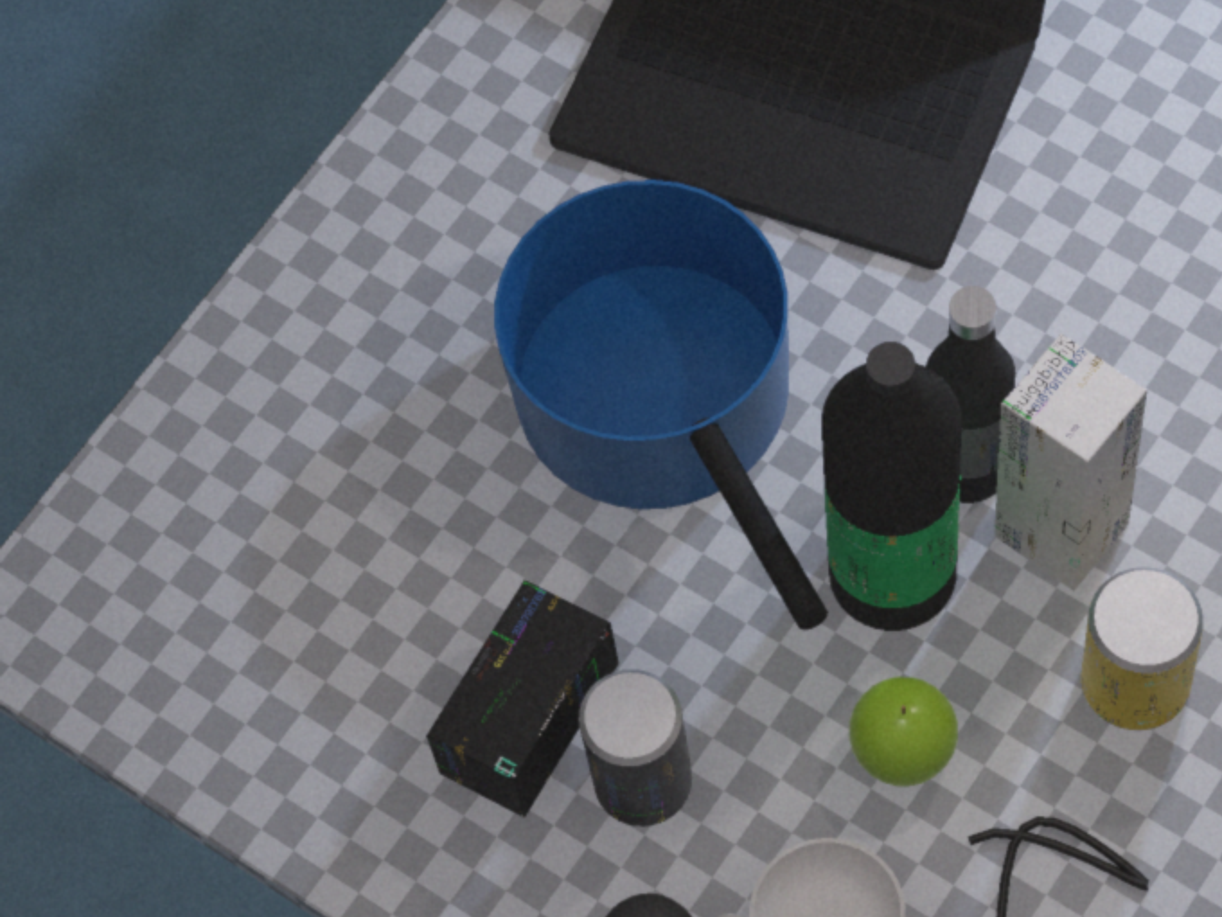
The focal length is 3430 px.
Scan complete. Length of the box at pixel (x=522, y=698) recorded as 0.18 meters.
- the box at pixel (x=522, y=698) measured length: 0.18 meters
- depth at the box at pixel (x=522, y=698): 2.85 meters
